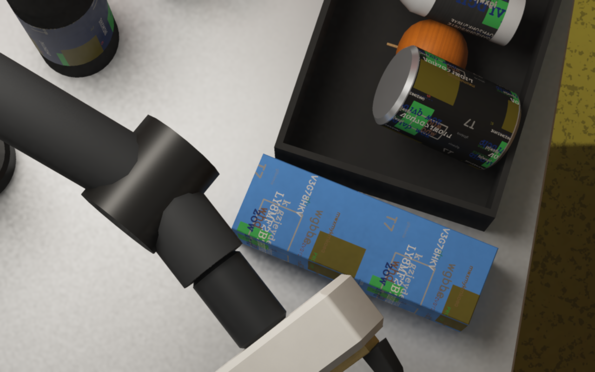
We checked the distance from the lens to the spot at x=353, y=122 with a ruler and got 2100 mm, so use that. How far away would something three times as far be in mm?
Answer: 6300 mm
